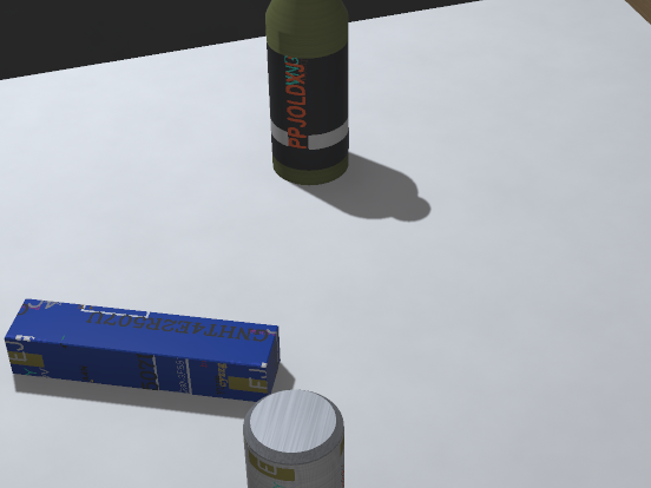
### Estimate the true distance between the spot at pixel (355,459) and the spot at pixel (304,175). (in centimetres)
31

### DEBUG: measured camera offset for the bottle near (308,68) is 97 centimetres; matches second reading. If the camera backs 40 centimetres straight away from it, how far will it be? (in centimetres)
137

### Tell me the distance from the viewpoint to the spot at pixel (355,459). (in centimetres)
80

